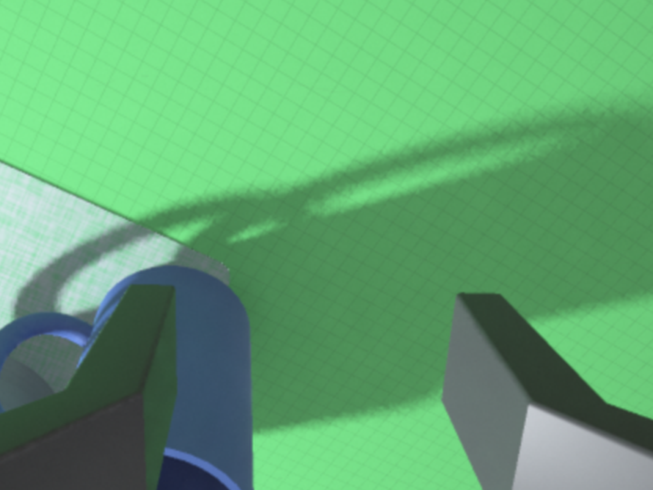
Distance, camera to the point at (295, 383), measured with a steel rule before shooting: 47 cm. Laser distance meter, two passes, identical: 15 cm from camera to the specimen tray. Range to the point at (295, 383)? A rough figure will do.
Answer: 47 cm
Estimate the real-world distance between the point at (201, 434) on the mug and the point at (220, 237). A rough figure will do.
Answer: 15 cm
